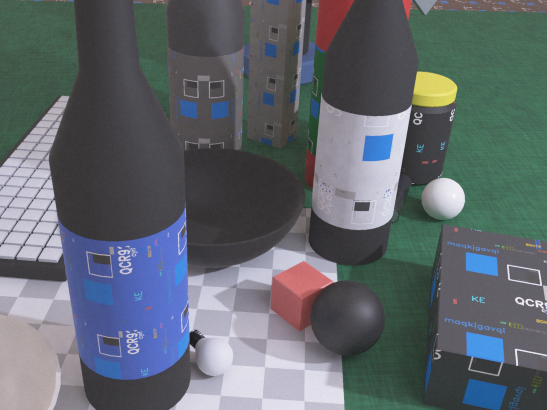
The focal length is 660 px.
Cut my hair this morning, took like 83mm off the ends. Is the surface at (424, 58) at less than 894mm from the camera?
no
